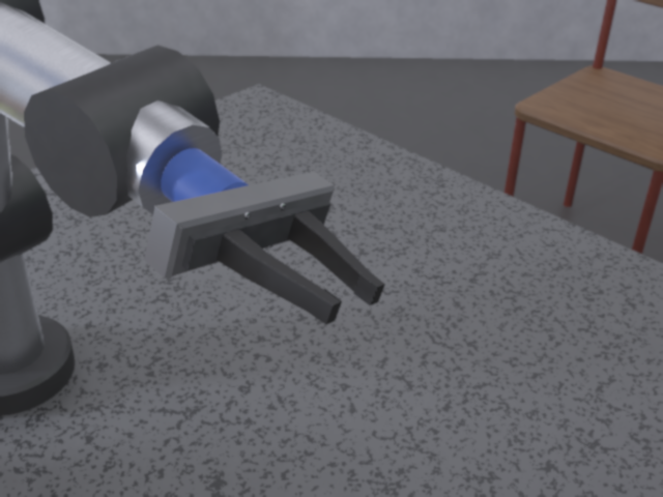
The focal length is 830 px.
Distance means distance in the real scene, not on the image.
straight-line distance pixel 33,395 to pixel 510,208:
69.6 centimeters
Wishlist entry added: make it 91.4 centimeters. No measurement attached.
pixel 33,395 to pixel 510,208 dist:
69.6 centimeters
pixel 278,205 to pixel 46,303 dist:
53.8 centimeters
